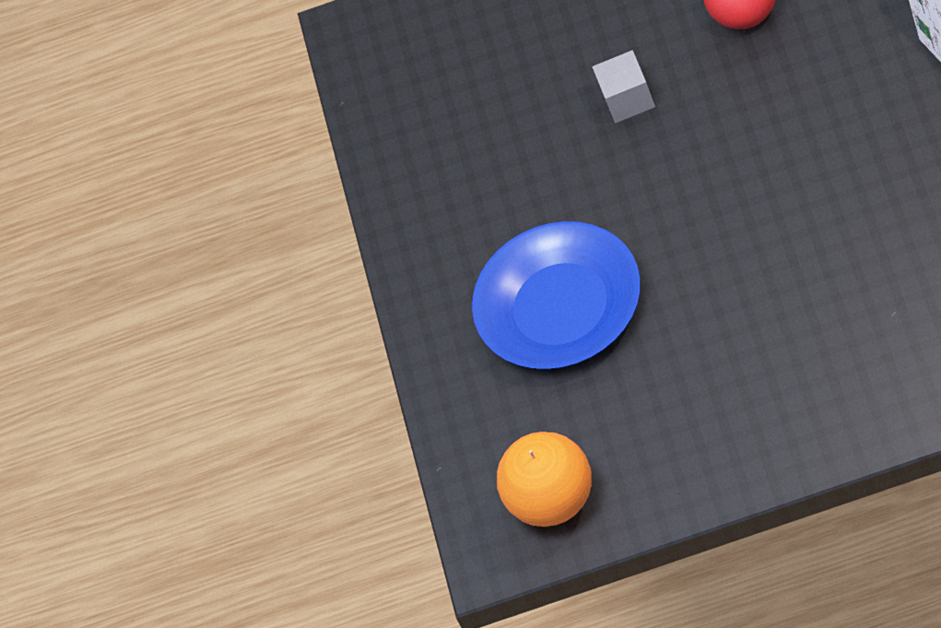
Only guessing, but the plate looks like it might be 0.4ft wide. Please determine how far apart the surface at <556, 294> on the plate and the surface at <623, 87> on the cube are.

Roughly 0.6ft.

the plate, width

Roughly 0.5ft.

